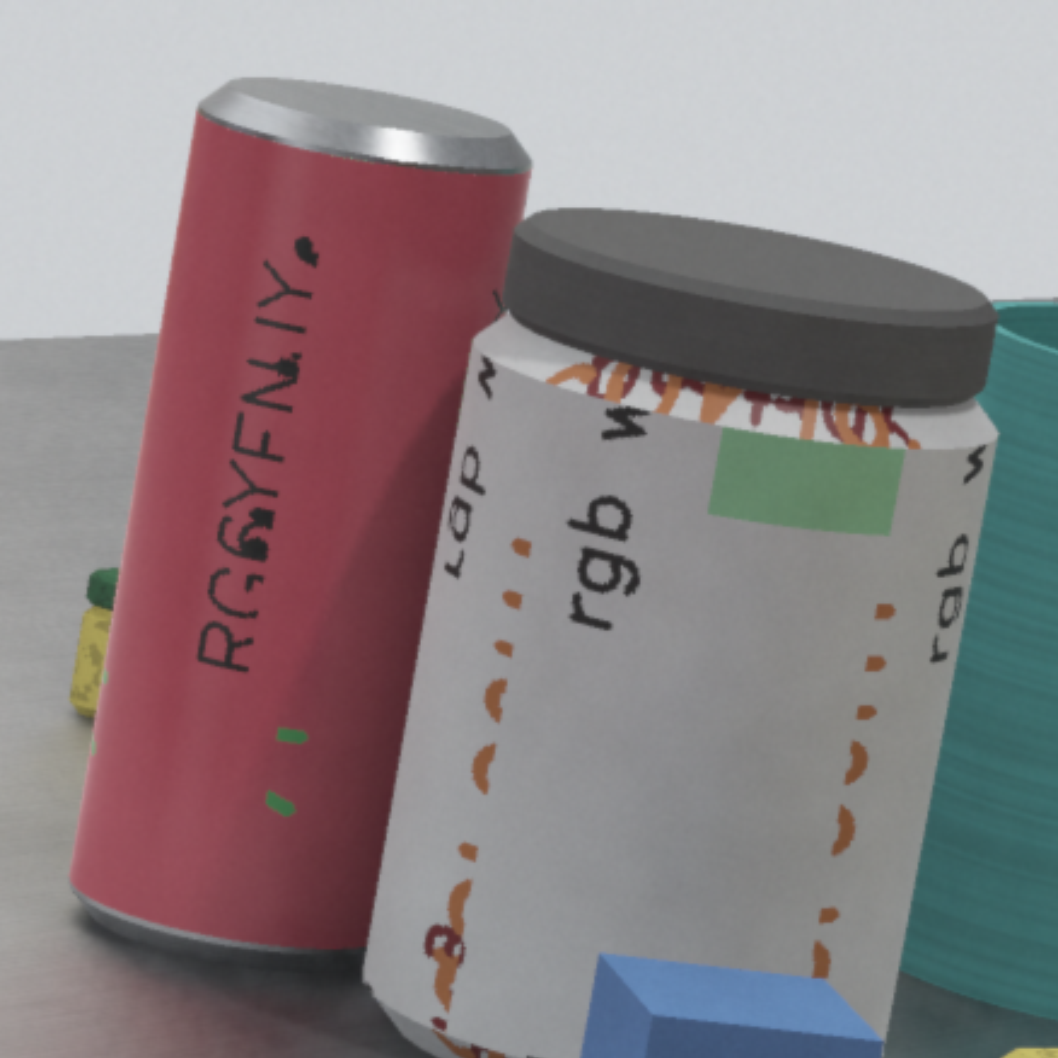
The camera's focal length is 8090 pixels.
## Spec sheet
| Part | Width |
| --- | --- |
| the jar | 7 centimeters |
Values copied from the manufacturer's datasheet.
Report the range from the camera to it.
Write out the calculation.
Actual size = 7.0 cm (as stated)
Endpoints: (423, 622), (944, 712)
Apparent size = √((944 - 423)² + (712 - 622)²) = 529 px
Depth = focal length × actual size / apparent size = 8090 × 7.0 / 529 = 107.1 cm
